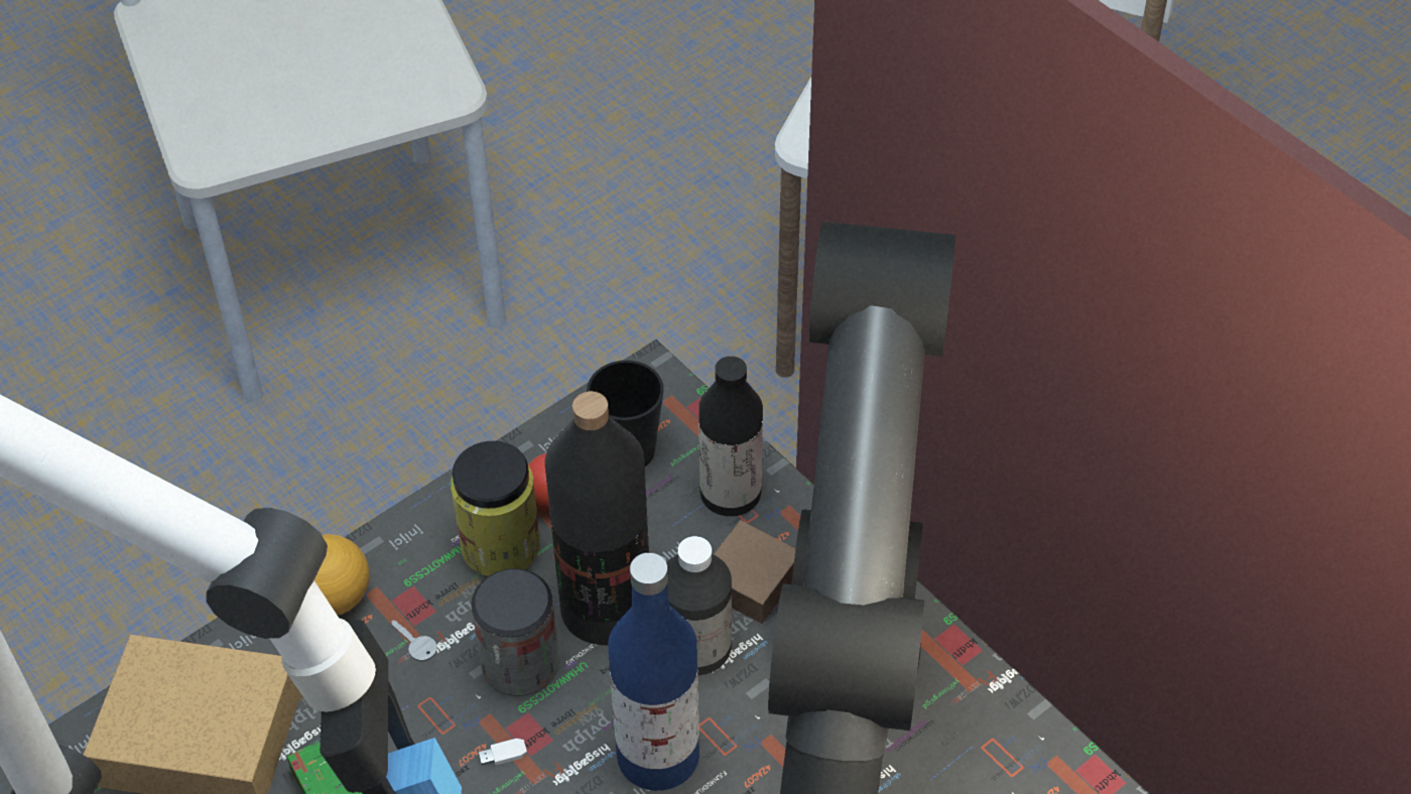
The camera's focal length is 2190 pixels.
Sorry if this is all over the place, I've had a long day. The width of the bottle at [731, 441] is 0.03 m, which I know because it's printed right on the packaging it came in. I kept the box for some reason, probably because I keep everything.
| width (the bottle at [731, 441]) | 0.03 m |
